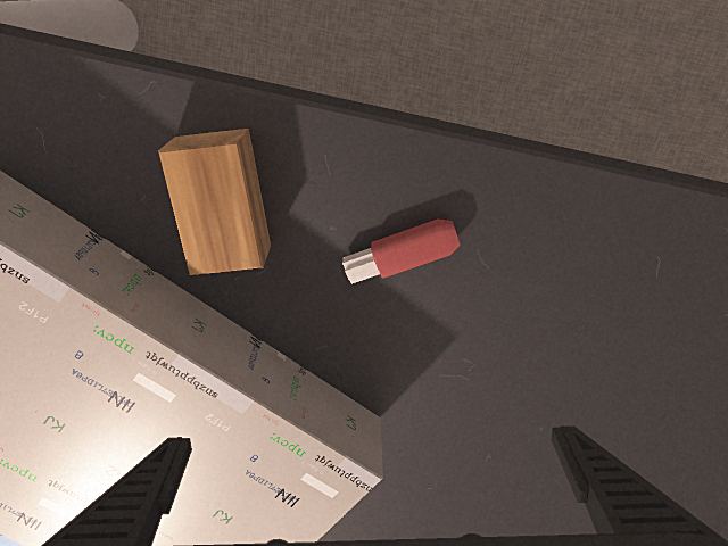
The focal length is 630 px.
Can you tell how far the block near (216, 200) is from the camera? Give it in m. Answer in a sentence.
The camera sees the block near (216, 200) at a depth of 0.264 m.
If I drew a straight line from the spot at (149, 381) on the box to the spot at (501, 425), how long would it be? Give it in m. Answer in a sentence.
A straight line from the spot at (149, 381) on the box to the spot at (501, 425) would be 0.188 m long.
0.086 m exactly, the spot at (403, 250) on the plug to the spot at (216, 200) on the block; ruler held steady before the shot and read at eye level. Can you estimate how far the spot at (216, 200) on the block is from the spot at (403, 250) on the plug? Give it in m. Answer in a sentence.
Going straight from the spot at (403, 250) on the plug to the spot at (216, 200) on the block covers 0.086 m.
